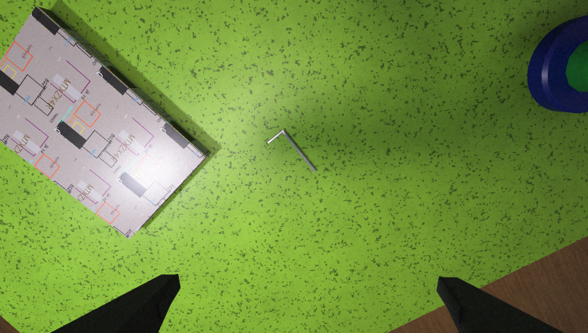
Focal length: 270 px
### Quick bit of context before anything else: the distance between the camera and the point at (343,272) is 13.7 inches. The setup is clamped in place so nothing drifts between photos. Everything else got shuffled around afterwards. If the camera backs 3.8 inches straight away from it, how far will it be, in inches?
That would be 17.5 inches.

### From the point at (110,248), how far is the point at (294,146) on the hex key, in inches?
Measured point to point, the point at (294,146) on the hex key and the point at (110,248) are 10.4 inches apart.

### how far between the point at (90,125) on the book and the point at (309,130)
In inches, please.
The direct distance between the point at (90,125) on the book and the point at (309,130) works out to 8.9 inches.

